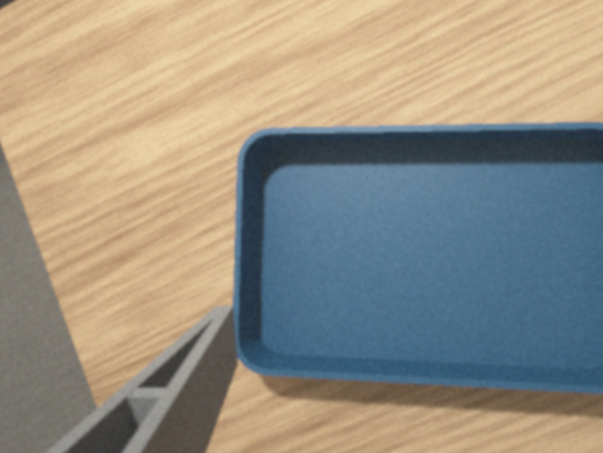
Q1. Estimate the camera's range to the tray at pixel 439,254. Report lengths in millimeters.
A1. Approximately 313 mm

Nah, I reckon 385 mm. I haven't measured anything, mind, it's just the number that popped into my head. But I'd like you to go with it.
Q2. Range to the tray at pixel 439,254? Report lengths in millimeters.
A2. Approximately 313 mm

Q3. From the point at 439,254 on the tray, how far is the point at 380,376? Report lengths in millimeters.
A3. Approximately 77 mm

